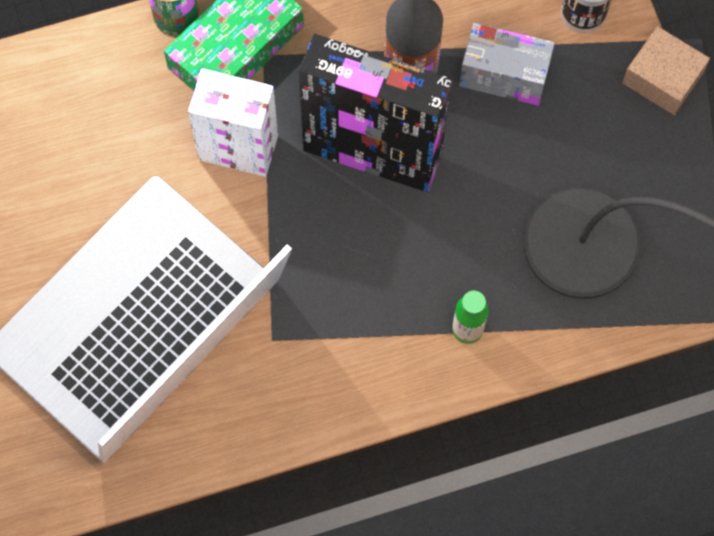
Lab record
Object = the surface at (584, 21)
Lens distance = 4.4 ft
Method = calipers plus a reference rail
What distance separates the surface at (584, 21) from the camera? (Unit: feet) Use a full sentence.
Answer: Seen from the camera, the surface at (584, 21) lies at a depth of 4.4 ft.
